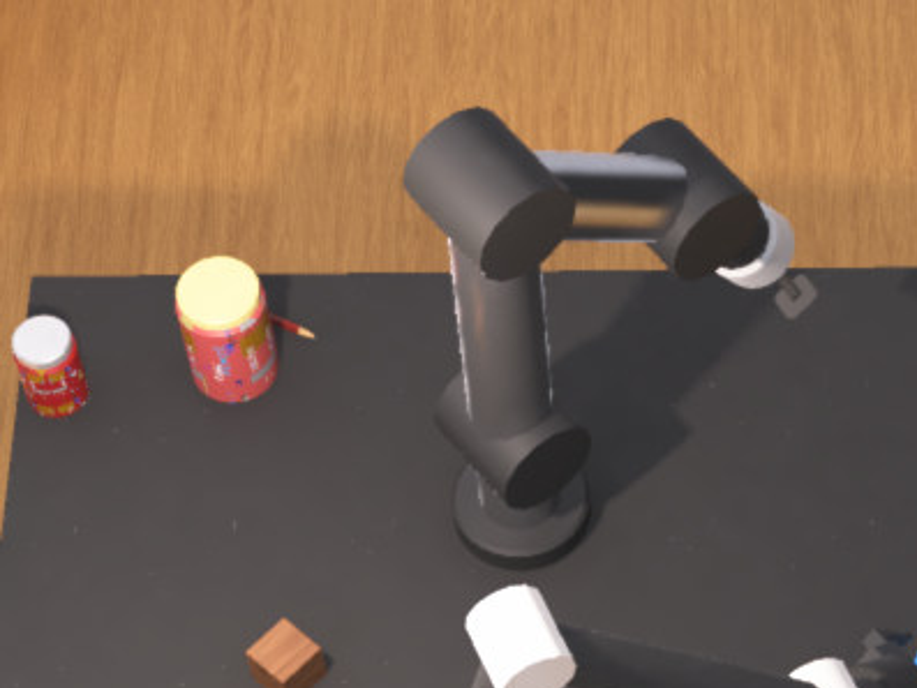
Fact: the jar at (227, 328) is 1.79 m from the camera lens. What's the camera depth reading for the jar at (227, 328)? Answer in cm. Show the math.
Distance from the camera ≈ 179.0 cm, as given
There's nothing to calculate: the depth is 179.0 cm.
